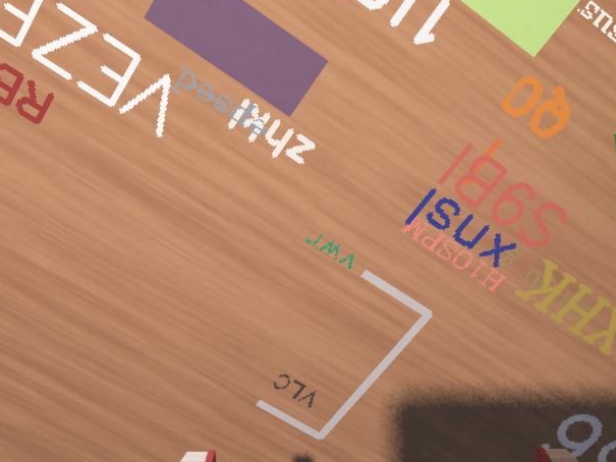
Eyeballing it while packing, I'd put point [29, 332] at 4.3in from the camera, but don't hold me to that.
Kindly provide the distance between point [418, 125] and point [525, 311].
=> 2.7in
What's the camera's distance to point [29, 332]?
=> 8.3in
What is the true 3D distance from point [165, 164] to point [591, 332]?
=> 5.5in
